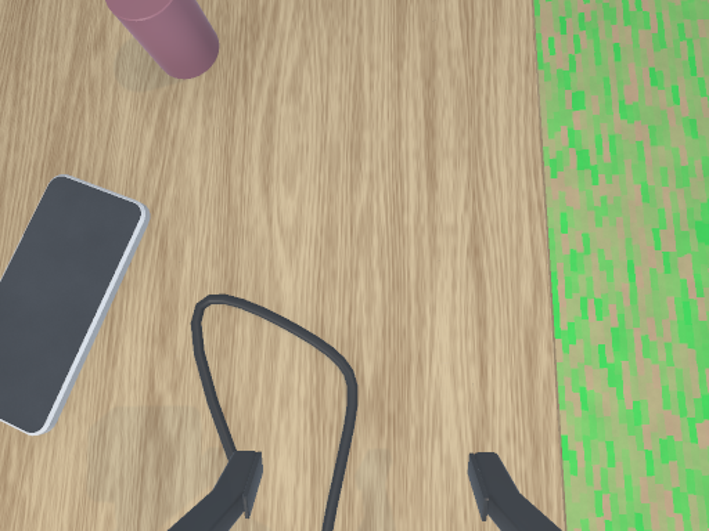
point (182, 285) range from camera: 25.5 cm.
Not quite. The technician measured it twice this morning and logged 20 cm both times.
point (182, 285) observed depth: 20 cm.
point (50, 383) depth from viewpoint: 19.2 cm.
